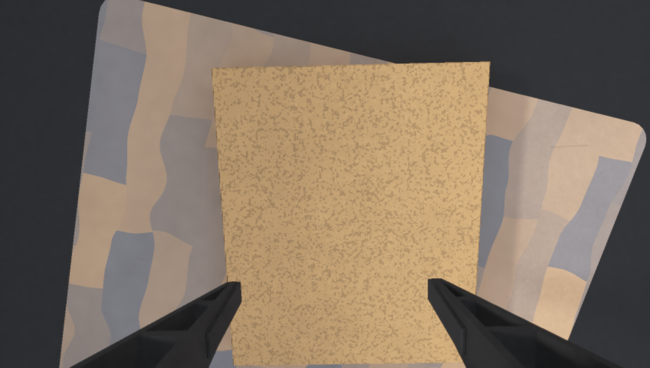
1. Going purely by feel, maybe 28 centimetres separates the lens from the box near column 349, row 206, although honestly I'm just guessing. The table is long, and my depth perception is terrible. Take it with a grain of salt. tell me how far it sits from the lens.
22.2 centimetres
